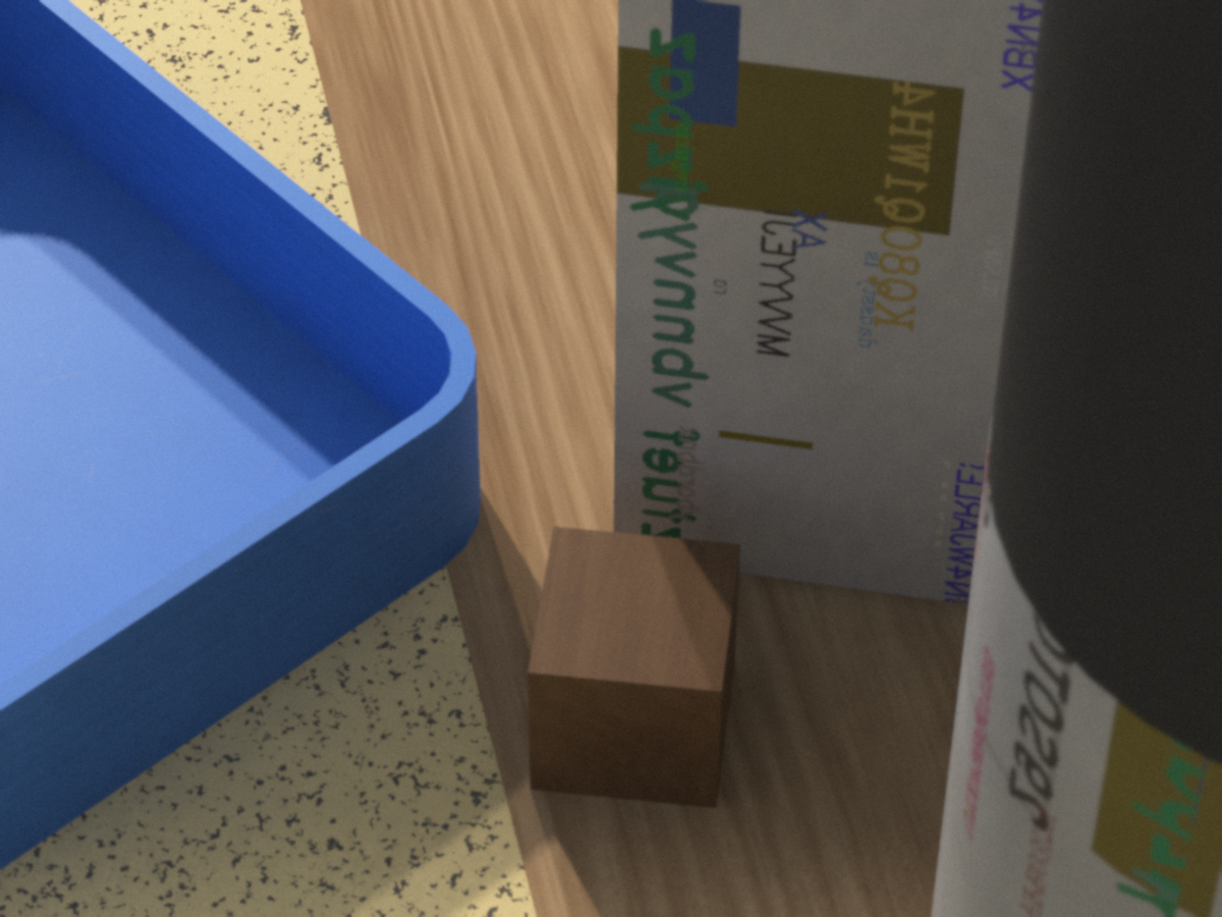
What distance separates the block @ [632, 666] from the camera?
0.547 m.
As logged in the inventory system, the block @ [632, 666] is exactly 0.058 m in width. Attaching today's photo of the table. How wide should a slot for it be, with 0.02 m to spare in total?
0.078 m.
